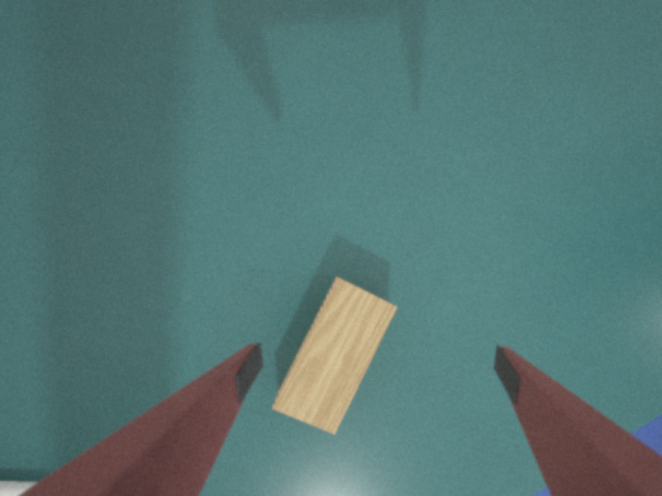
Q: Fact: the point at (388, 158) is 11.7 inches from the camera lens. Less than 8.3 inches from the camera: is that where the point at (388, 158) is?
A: No
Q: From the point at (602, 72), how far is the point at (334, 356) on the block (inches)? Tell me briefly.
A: 13.1 inches
